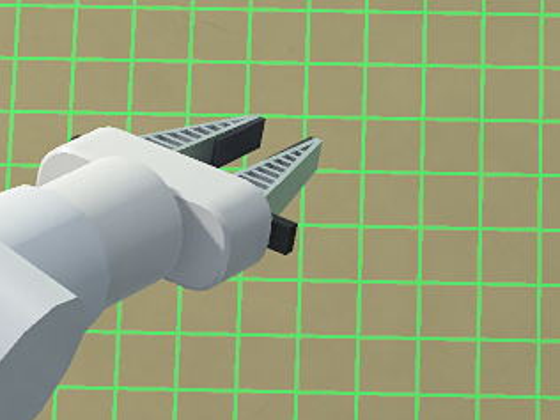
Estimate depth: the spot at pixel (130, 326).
Approx. 2.79 meters.
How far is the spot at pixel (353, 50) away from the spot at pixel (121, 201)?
Approx. 1.36 meters.
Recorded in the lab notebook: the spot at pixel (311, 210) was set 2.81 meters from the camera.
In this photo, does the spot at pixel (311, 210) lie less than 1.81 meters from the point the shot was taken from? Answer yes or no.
No.
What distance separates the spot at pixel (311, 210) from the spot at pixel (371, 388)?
Approx. 0.13 meters.
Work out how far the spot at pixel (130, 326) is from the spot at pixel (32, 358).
Approx. 1.37 meters.
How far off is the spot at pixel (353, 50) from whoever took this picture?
Approx. 2.85 meters.
